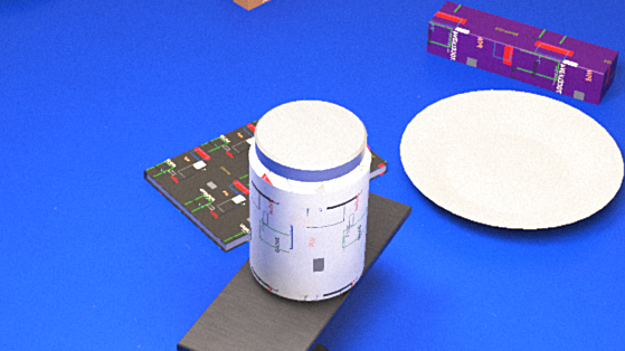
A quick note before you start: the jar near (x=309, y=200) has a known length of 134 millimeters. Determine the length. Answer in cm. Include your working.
True size ≈ 13.4 cm (from the question)
No estimate is needed, so the answer is 13.4 cm.
